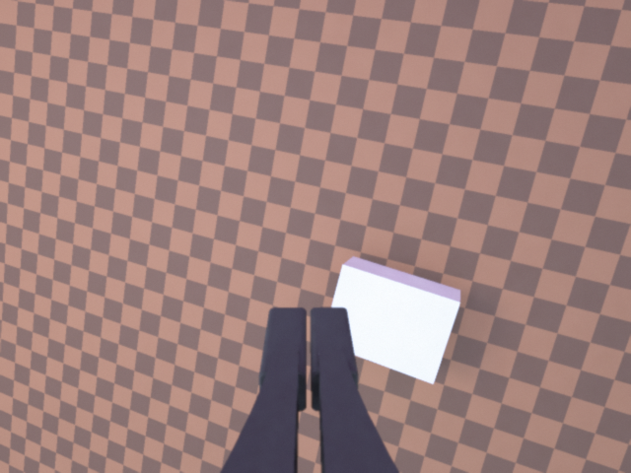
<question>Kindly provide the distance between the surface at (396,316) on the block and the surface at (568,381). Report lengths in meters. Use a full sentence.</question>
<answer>From the surface at (396,316) on the block to the surface at (568,381) it is 0.094 m.</answer>
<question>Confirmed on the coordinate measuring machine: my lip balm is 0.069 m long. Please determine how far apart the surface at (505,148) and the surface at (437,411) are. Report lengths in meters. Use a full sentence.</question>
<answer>From the surface at (505,148) to the surface at (437,411) it is 0.147 m.</answer>
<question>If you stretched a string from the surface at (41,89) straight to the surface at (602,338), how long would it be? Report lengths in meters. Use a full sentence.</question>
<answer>From the surface at (41,89) to the surface at (602,338) it is 0.367 m.</answer>
